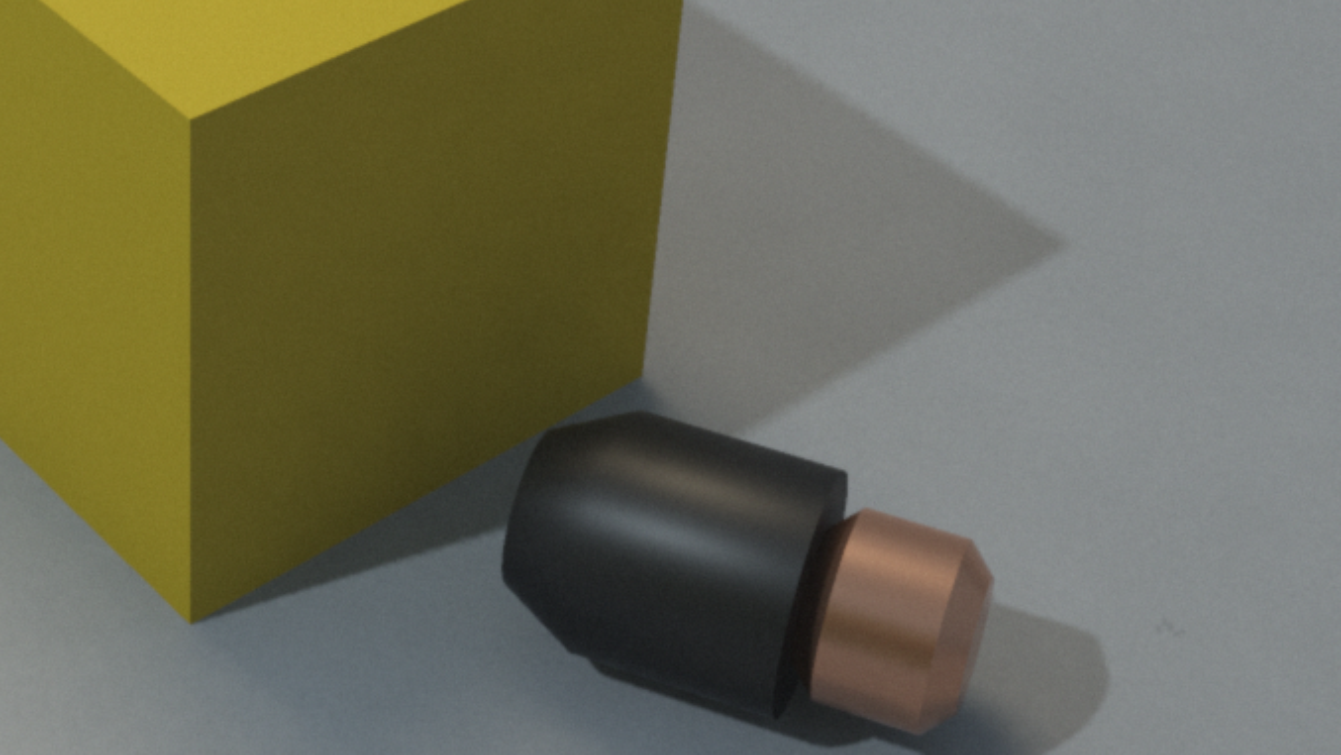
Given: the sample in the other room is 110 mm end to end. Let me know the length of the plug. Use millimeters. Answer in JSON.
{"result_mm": 39}

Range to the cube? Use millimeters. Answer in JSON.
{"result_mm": 231}

